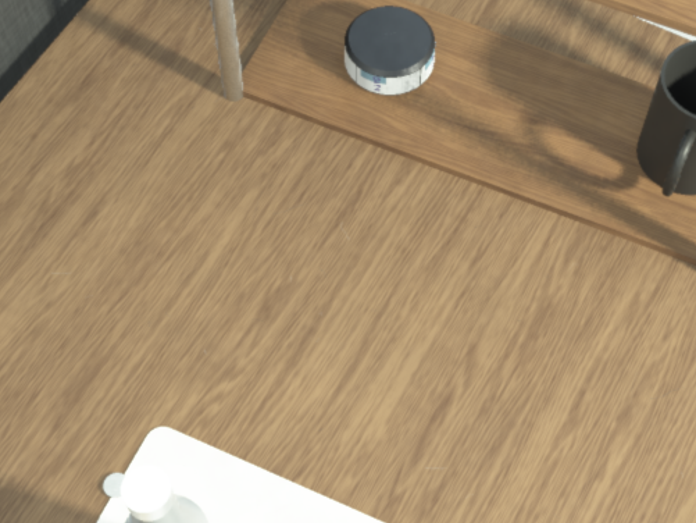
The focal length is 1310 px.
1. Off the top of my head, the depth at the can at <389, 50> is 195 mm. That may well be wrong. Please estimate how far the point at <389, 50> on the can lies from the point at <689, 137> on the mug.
~291 mm
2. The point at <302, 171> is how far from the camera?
It's 1195 mm away.
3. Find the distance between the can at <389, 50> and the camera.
About 1209 mm.
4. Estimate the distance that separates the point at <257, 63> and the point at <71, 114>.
Just about 181 mm.
